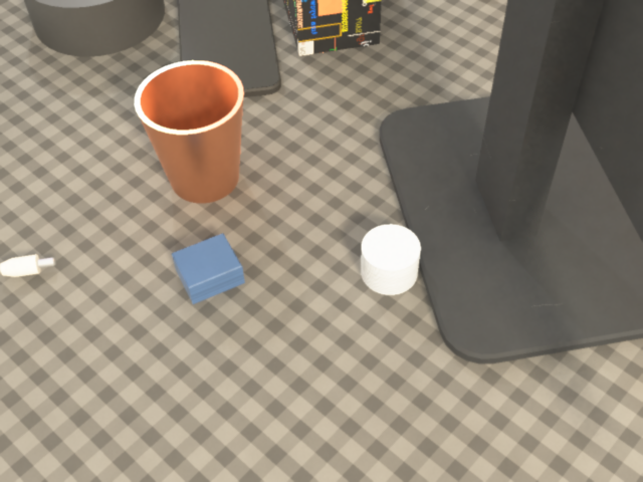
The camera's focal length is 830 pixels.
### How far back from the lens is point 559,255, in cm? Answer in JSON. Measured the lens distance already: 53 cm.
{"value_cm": 53}

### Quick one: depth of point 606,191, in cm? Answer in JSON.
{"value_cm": 56}

